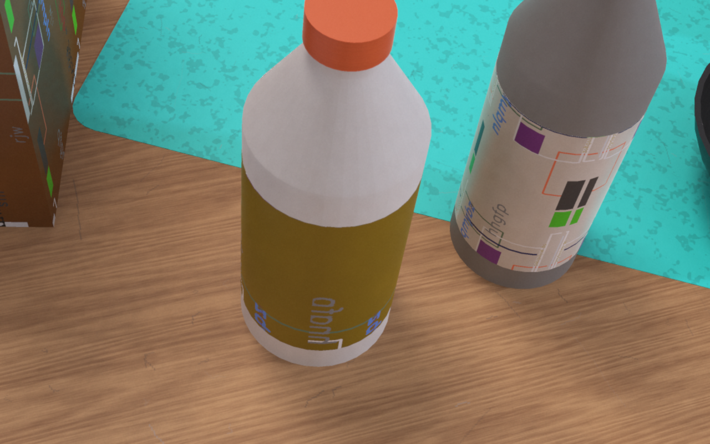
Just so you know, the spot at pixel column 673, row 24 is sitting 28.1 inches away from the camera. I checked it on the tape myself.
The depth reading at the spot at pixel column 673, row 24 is 28.1 inches.
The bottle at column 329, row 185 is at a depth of 16.4 inches.
